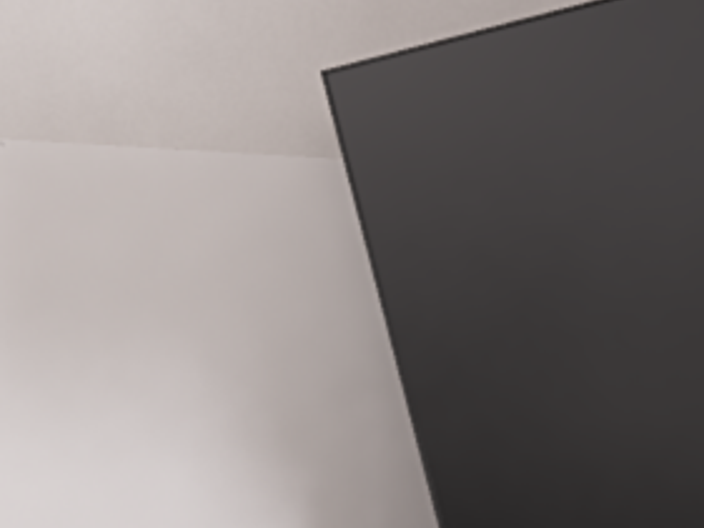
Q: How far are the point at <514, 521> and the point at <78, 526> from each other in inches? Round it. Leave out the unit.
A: 3
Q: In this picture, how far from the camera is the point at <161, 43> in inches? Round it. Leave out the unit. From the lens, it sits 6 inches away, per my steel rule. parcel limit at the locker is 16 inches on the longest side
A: 6
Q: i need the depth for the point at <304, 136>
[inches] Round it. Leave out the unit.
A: 6
